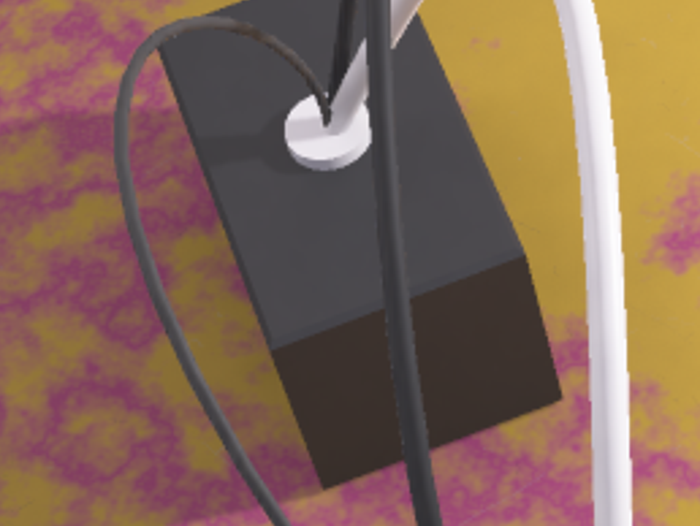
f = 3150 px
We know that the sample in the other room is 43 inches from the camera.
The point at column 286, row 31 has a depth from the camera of 37.1 inches.
